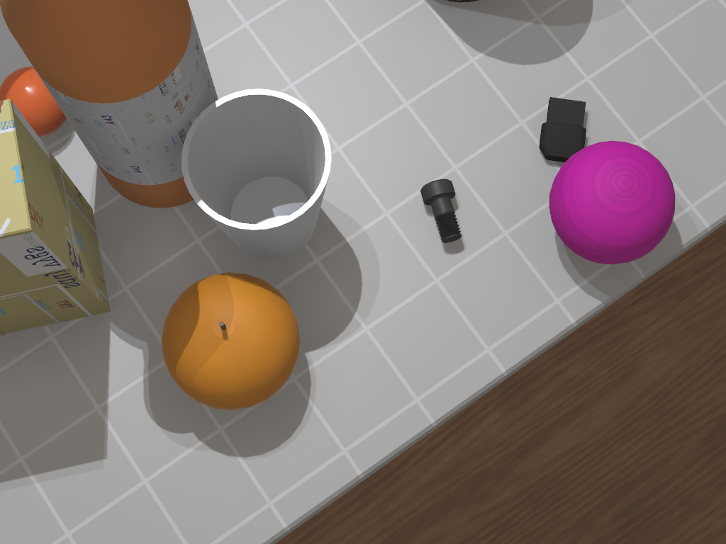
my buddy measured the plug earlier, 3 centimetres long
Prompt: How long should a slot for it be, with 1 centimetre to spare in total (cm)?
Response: 4 centimetres

